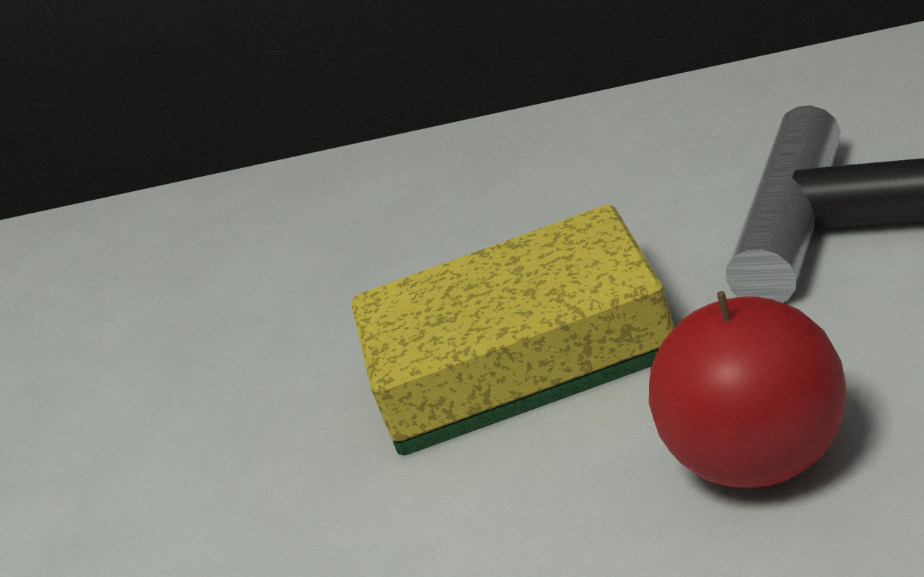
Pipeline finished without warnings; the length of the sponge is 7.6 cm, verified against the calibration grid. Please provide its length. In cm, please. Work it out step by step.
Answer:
Physical size ≈ 7.6 cm, as given
Answer: 7.6 cm
